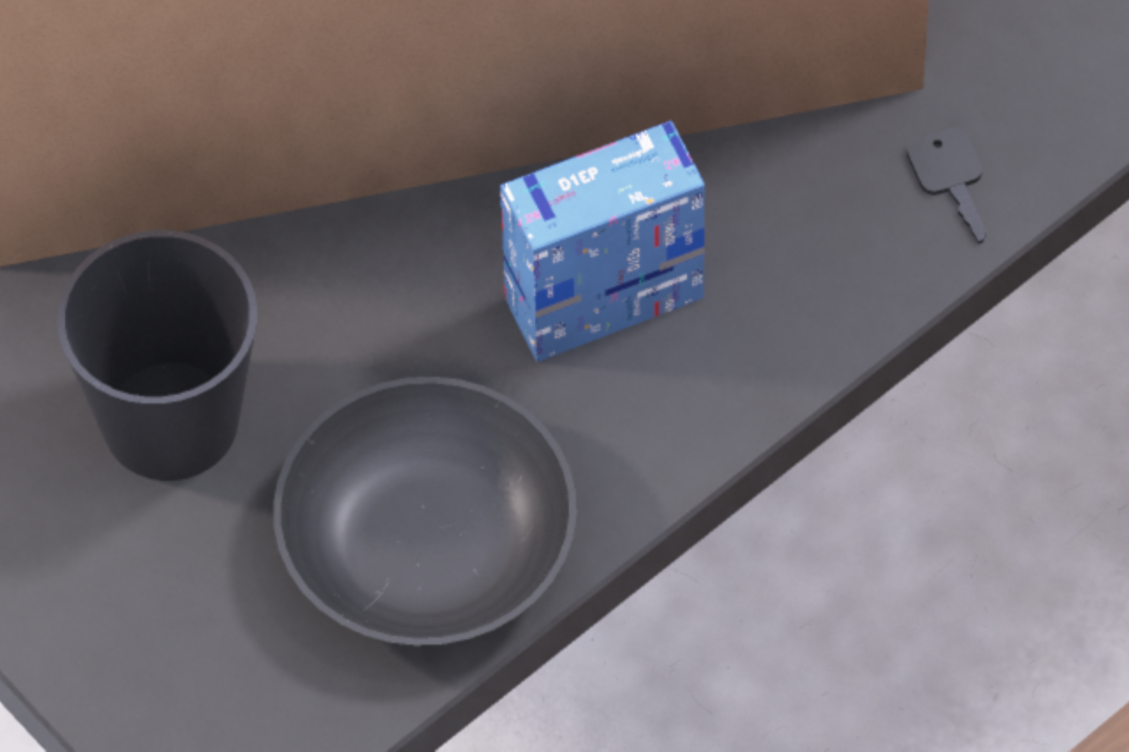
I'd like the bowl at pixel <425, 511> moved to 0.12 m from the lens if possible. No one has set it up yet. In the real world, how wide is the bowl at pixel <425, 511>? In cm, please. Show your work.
Depth: about 267.8 cm
Edge pixels: (273, 510), (575, 510)
Apparent size = 575 - 273 = 302 px
Focal length: about 6690 px
True size = depth * apparent size / focal length = 267.8 * 302 / 6690 = 12.1 cm
